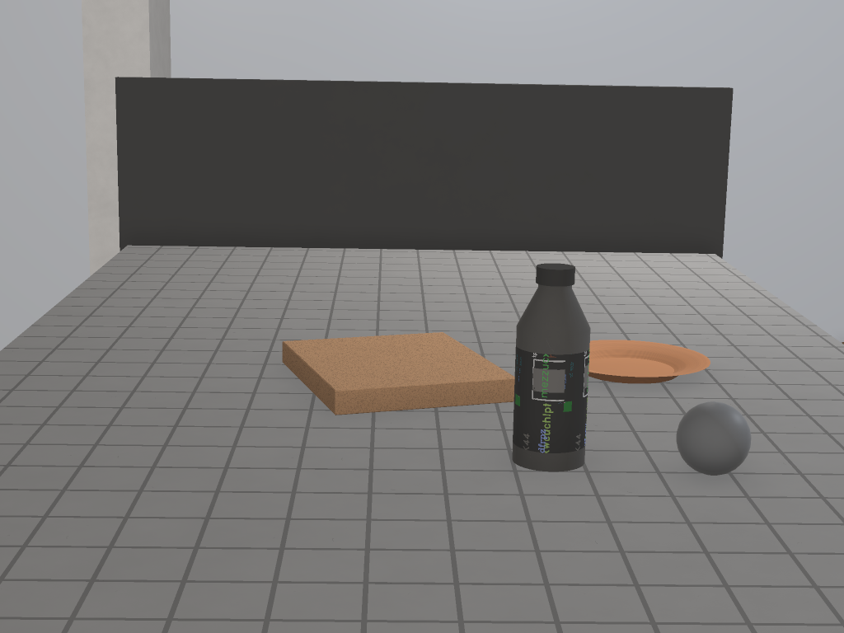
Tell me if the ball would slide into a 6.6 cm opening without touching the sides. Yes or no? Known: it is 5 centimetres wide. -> yes
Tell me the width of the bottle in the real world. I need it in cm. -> 5.1 cm wide.
